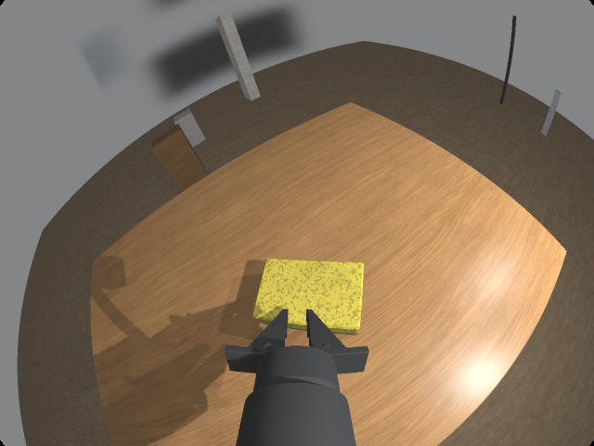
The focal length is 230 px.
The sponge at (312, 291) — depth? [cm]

22.1 cm.

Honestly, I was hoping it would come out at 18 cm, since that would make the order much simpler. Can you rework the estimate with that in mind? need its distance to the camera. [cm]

22.1 cm.

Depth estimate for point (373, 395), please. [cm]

17.5 cm.

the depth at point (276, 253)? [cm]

30.4 cm.

